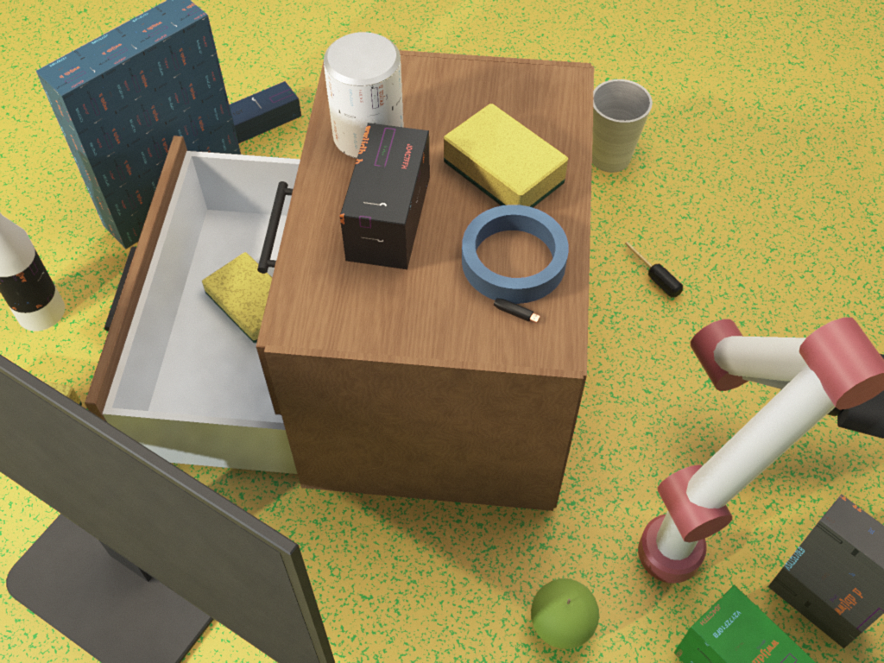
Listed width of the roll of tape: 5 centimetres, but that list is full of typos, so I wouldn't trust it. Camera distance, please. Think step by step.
Physical span ≈ 9.9 cm
Edge pixels: (461, 245), (565, 262)
Span in pixels = √((565 − 461)² + (262 − 245)²) = 105 px
Focal length ≈ 1020 px
Depth = focal length × physical span / span in pixels = 1020 × 9.9 / 105 = 96.2 cm
